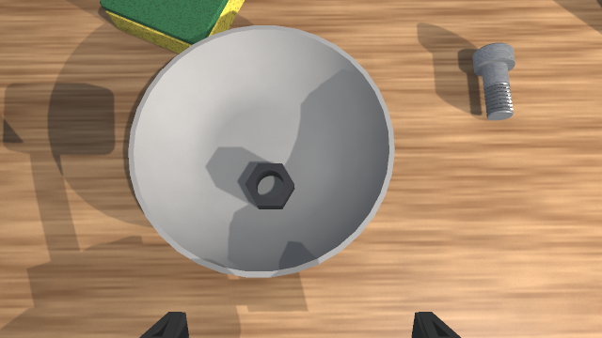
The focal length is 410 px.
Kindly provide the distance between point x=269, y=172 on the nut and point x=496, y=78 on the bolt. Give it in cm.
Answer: 15.6cm
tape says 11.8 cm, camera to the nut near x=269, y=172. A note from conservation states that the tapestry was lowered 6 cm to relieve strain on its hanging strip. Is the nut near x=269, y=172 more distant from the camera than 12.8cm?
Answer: No
